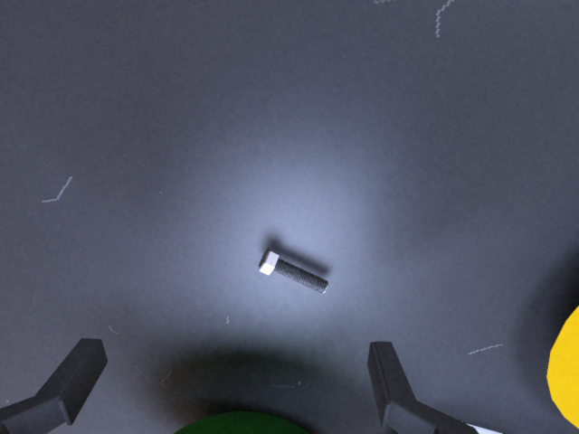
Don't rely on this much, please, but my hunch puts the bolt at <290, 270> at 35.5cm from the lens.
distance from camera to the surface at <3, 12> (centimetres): 10.7
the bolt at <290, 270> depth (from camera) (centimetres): 15
